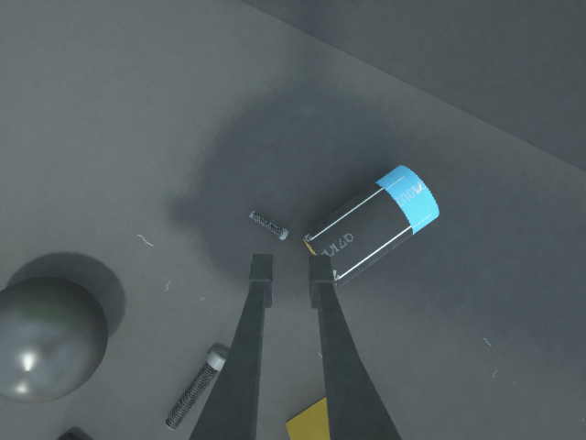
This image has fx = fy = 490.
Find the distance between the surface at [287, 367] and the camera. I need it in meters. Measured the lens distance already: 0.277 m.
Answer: Depth: 0.277 m.
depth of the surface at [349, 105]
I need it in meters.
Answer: Depth: 0.242 m.
